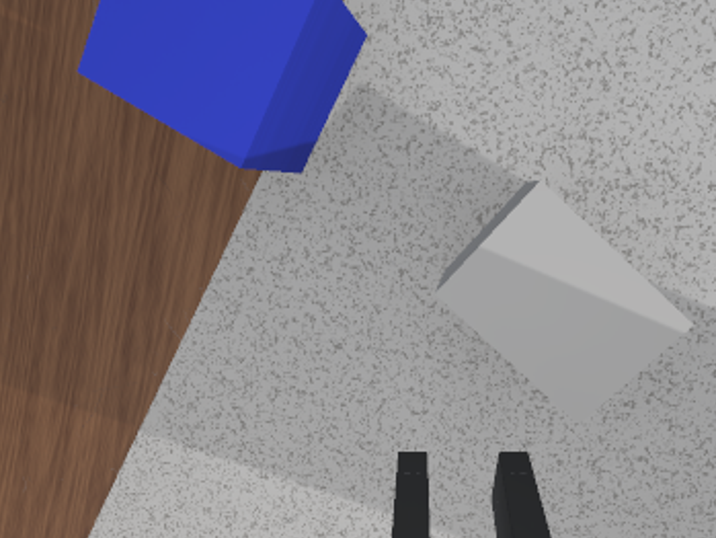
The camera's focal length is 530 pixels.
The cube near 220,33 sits 11.8 cm from the camera.
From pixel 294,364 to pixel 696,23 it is 14.3 cm.
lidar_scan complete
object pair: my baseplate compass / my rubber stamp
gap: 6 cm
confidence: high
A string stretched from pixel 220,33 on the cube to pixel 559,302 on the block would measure 9.1 cm.
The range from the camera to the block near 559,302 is 11.3 cm.
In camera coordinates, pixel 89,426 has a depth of 19.2 cm.
